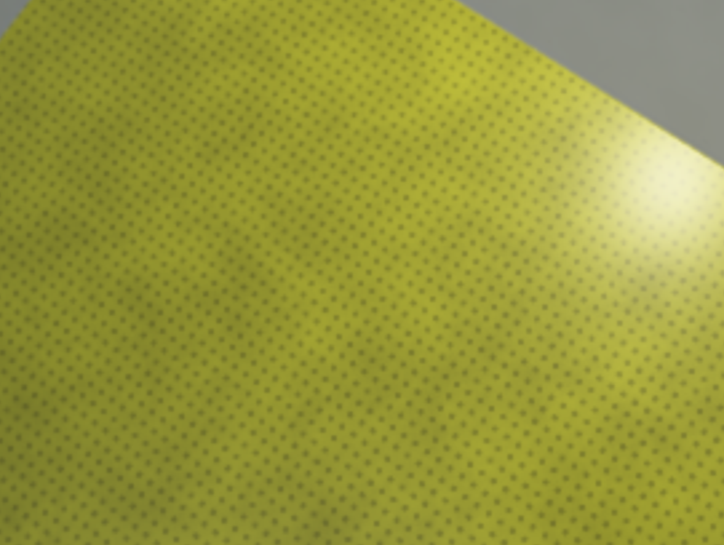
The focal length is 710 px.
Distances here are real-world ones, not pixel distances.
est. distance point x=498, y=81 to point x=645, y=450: 10.3 in
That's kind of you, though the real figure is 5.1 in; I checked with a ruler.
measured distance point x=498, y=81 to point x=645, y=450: 5.1 in
